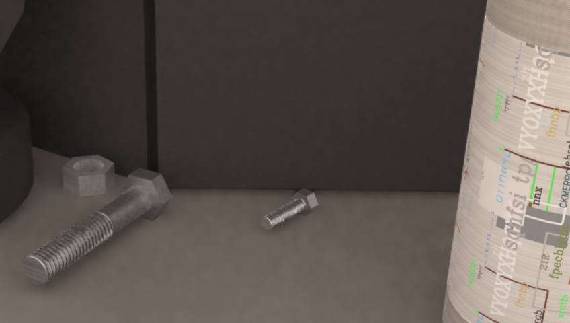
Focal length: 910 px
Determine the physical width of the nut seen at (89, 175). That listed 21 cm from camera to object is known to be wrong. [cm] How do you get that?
Depth ≈ 39.3 cm
Opposite edges: (63, 178), (114, 173)
Span in the image = √((114 - 63)² + (178 - 173)²) = 51 px
Real span = depth · span in the image / focal length = 39.3 · 51 / 910 = 2.2 cm
